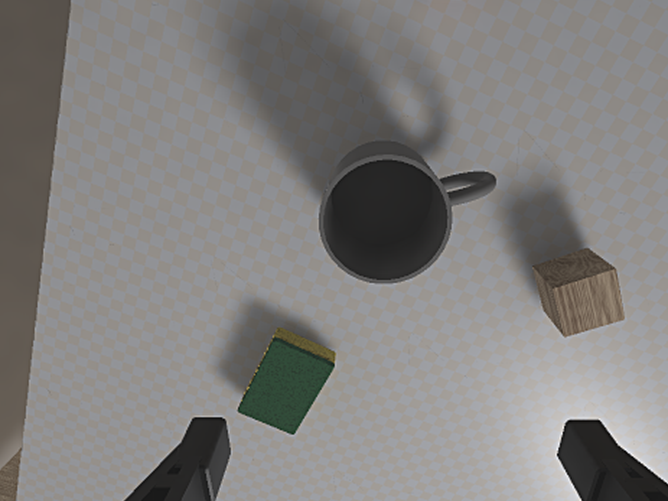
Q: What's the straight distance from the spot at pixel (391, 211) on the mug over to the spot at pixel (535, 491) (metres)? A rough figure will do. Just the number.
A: 0.36
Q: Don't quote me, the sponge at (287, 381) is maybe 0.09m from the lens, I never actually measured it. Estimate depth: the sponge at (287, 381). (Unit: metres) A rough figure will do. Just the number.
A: 0.4
